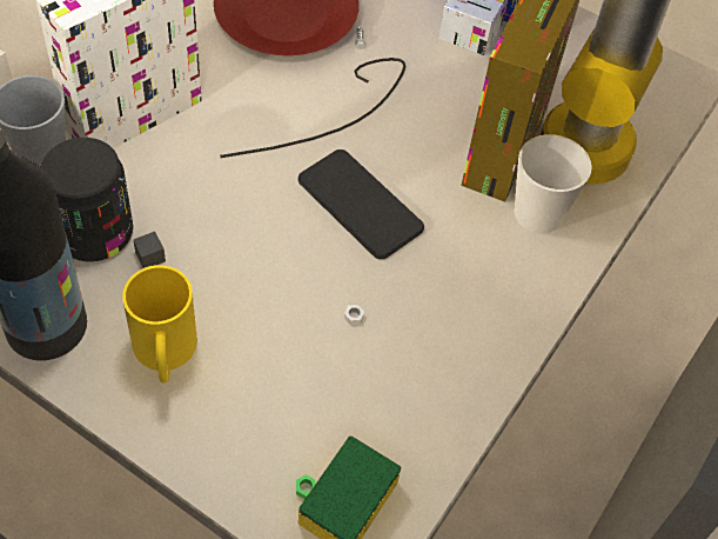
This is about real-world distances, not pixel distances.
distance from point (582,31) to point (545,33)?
approx 0.343 metres
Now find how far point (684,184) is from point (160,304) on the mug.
About 1.401 metres apart.
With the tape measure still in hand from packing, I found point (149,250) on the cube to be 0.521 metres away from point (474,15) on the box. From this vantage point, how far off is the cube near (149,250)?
The camera is 1.23 metres from the cube near (149,250).
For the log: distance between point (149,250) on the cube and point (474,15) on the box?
I get 0.521 metres.
